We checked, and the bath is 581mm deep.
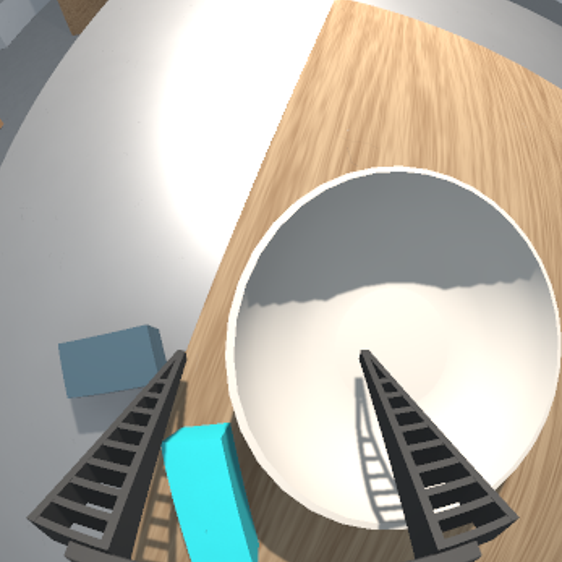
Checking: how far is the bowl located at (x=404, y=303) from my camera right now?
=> 160mm
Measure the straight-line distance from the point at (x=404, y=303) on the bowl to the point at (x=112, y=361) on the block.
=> 144mm
